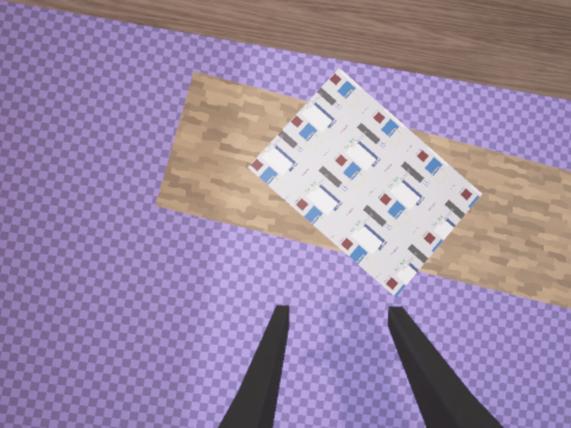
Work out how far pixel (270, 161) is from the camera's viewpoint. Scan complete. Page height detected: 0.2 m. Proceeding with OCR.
0.442 m
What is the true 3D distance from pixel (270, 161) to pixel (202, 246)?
0.162 m
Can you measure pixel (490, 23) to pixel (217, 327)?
1.477 m
